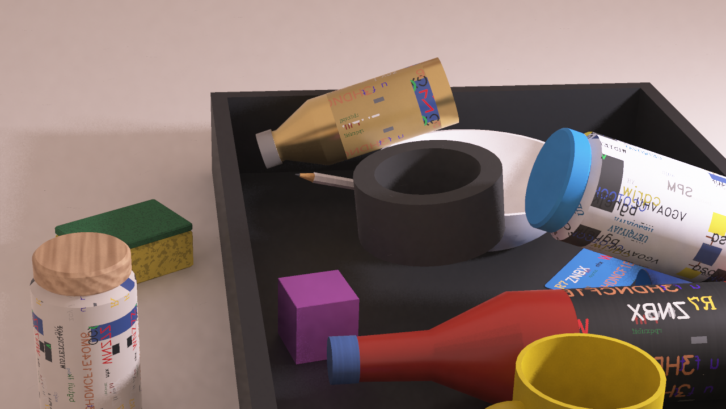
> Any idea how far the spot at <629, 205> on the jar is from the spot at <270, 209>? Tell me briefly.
Somewhere around 369 mm.
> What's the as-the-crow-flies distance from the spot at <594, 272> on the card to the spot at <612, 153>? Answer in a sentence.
It comes to 199 mm.
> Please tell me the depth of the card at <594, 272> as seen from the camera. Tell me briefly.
Maybe 1041 mm.
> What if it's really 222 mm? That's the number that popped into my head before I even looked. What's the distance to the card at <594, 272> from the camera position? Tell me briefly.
Maybe 1041 mm.
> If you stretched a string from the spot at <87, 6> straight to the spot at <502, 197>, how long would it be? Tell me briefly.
Somewhere around 859 mm.
